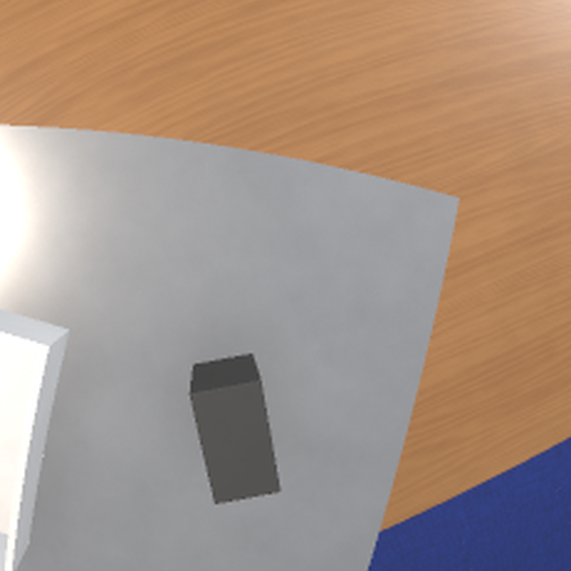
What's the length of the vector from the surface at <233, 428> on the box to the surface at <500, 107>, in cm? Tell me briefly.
Estimated: 26.1 cm.

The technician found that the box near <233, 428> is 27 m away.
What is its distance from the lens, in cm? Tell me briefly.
27 m can't be right. It looks like about 26.7 cm.

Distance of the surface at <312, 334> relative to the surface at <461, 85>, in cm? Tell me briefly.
About 18.7 cm apart.

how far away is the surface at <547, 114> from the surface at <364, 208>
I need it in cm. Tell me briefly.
approx 14.9 cm

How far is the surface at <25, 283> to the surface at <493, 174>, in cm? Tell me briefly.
My estimate is 29.6 cm.

